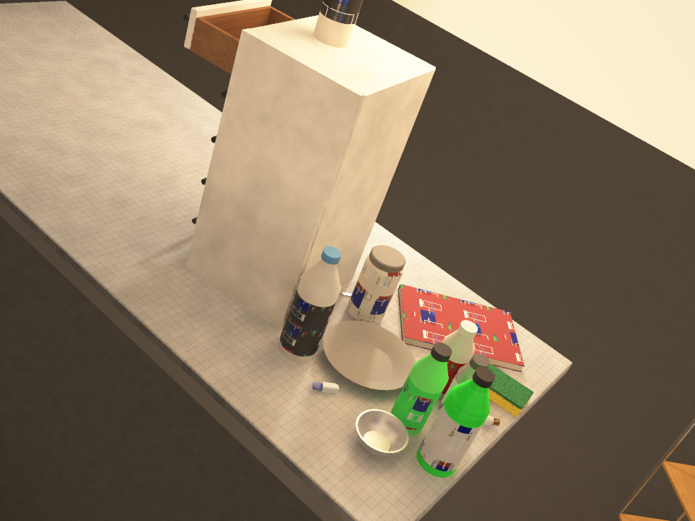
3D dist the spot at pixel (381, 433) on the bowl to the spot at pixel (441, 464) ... 10.8 cm
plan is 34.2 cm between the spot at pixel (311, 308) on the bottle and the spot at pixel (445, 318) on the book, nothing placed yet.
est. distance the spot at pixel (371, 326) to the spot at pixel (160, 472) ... 51.3 cm
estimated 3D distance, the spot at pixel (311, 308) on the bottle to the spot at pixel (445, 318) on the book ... 37.3 cm
